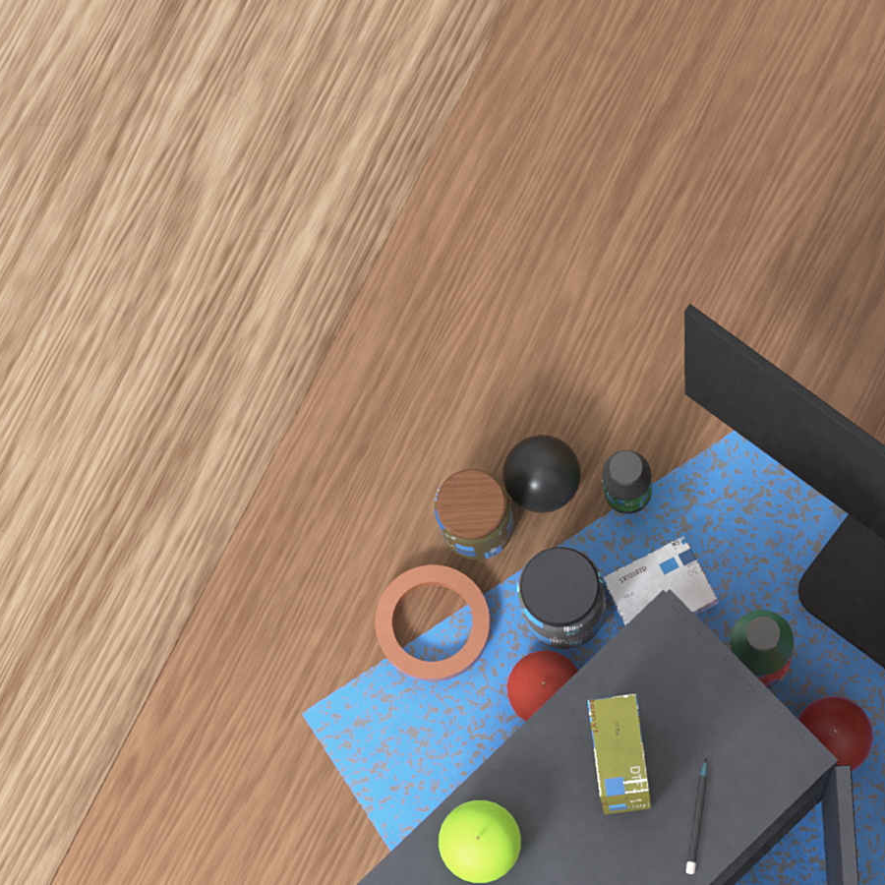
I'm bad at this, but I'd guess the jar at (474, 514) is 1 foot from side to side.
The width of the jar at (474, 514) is 0.2 feet.
